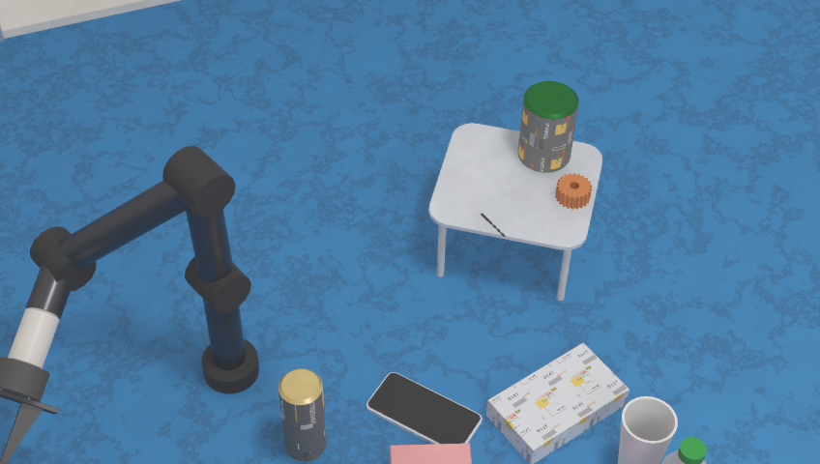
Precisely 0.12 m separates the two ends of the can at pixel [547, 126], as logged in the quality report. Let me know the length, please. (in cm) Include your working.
Physical size ≈ 12.0 cm, as given
No estimate is needed, so the answer is 12.0 cm.
